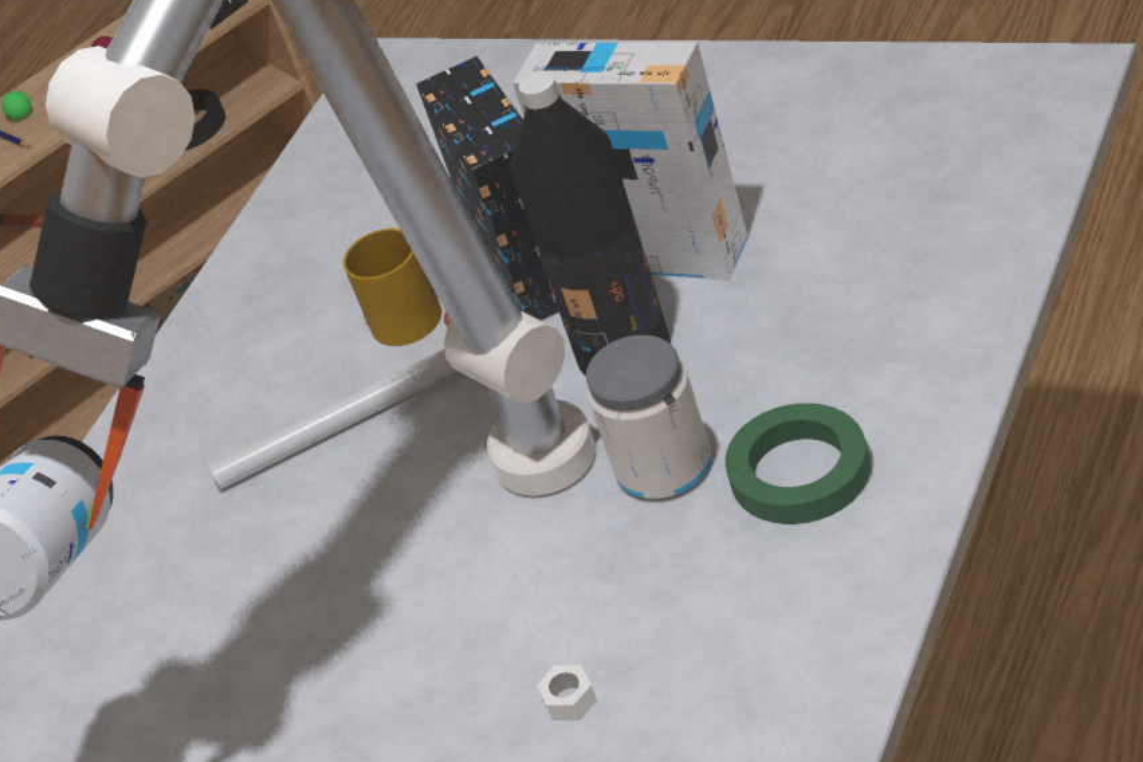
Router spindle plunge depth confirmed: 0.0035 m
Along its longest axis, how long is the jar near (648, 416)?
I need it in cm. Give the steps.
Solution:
Depth ≈ 175.6 cm
Edges: (622, 338), (673, 493)
Size in pixels = √((673 - 622)² + (493 - 338)²) = 163 px
Focal length ≈ 2100 px
Physical size = depth · size in pixels / focal length = 175.6 · 163 / 2100 = 13.6 cm
